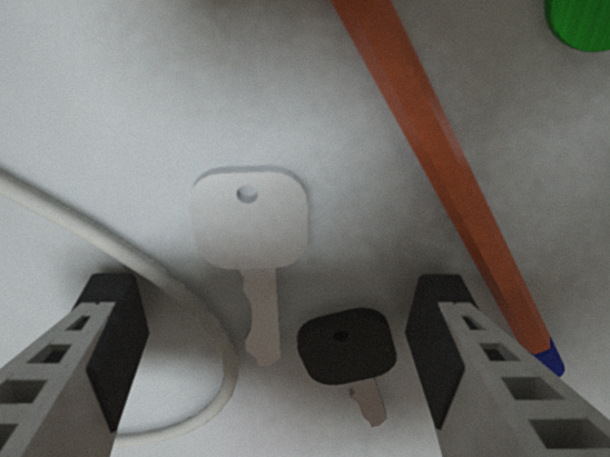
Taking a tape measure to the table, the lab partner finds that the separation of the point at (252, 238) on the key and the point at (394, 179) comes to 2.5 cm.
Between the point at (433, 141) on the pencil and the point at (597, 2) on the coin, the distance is 2.5 cm.
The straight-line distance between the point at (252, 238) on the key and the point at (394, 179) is 2.5 cm.
